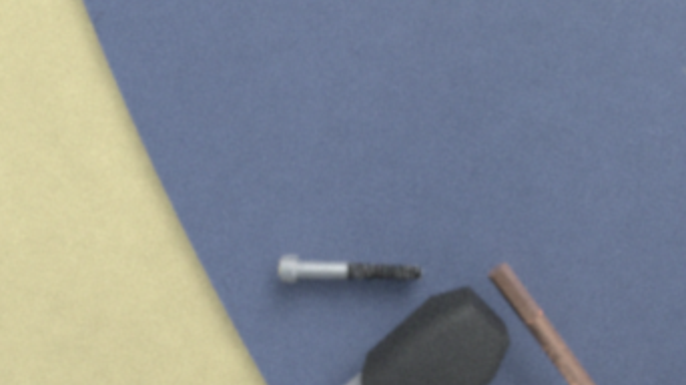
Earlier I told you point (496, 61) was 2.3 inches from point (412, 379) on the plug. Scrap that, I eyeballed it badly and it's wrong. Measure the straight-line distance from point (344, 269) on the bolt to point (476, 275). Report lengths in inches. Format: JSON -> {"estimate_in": 0.9}
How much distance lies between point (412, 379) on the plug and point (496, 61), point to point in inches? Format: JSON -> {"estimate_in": 2}
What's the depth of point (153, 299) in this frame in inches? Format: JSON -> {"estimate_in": 4.5}
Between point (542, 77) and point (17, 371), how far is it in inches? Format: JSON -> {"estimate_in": 4.8}
